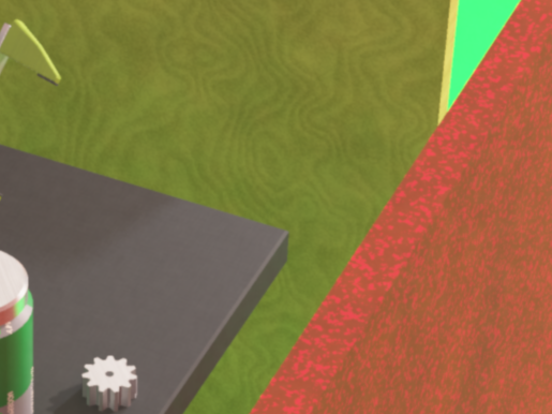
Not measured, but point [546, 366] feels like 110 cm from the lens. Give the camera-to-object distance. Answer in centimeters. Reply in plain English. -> The depth of point [546, 366] is 157 cm.
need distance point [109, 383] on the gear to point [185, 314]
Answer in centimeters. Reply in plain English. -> In the real scene, point [109, 383] on the gear and point [185, 314] are separated by 10 cm, point to point.
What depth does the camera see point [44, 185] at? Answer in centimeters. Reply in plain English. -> The depth of point [44, 185] is 218 cm.
